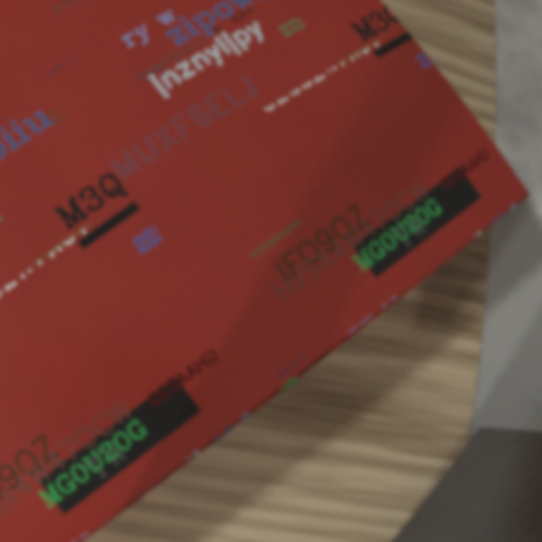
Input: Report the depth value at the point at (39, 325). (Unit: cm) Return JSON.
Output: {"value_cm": 10.5}
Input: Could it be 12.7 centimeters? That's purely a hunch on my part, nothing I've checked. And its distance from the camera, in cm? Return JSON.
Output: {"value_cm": 10.5}
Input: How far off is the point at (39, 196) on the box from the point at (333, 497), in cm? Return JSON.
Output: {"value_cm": 8.9}
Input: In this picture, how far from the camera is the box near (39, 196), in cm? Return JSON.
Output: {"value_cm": 10.9}
